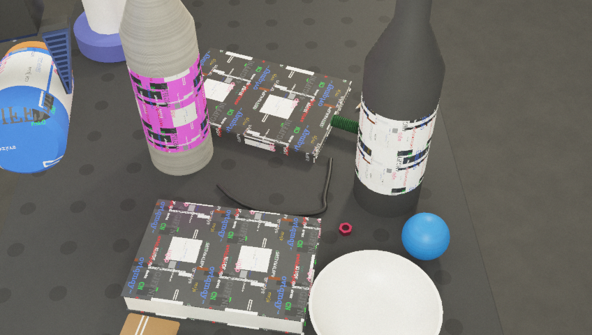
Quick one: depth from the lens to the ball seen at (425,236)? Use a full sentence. In camera coordinates, the ball seen at (425,236) has a depth of 0.654 m.
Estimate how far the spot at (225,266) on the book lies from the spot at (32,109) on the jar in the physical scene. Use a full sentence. Going straight from the spot at (32,109) on the jar to the spot at (225,266) on the book covers 0.237 m.
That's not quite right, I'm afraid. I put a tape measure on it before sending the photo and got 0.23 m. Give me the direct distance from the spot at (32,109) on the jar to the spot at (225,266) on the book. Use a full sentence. The spot at (32,109) on the jar and the spot at (225,266) on the book are 0.23 m apart.
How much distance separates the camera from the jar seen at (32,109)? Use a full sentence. The jar seen at (32,109) is at a depth of 0.524 m.
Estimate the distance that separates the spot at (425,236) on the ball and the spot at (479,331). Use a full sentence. Measured point to point, the spot at (425,236) on the ball and the spot at (479,331) are 0.102 m apart.
